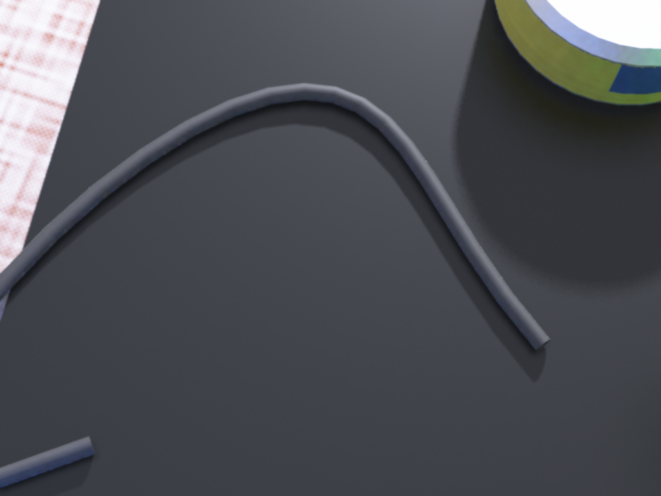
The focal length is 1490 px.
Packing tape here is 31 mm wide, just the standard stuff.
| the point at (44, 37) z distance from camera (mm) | 493 |
